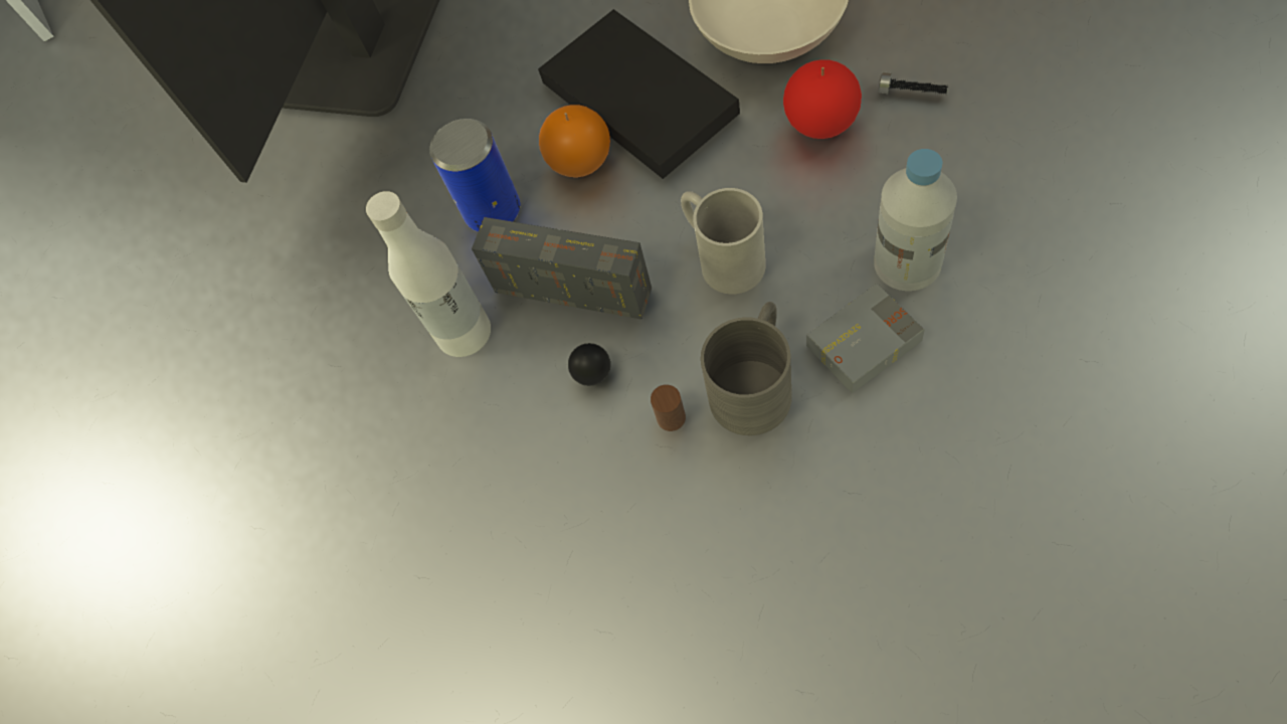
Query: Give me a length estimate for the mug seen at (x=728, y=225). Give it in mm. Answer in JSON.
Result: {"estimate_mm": 105}
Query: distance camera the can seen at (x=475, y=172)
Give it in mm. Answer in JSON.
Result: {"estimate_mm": 1027}
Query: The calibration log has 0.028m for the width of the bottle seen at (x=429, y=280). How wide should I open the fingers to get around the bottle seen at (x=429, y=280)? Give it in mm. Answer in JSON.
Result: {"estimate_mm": 28}
